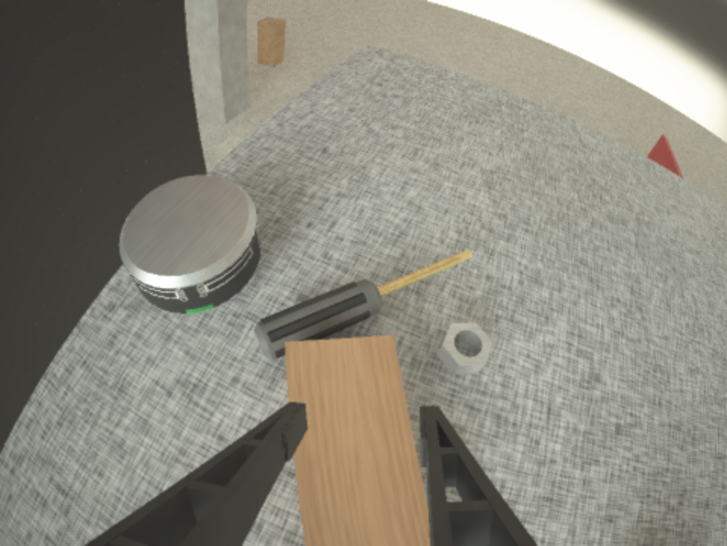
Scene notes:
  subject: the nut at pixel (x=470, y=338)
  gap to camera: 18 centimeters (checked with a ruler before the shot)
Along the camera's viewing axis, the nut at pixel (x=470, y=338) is 18 centimeters out.
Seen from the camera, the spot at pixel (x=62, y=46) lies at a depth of 29 centimeters.
